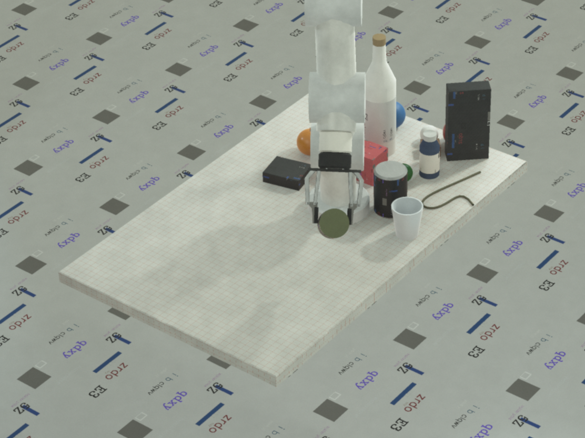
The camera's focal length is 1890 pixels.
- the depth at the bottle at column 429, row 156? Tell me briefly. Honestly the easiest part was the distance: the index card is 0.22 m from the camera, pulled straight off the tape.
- The camera is 4.25 m from the bottle at column 429, row 156.
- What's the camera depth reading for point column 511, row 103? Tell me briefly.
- It's 5.9 m away.
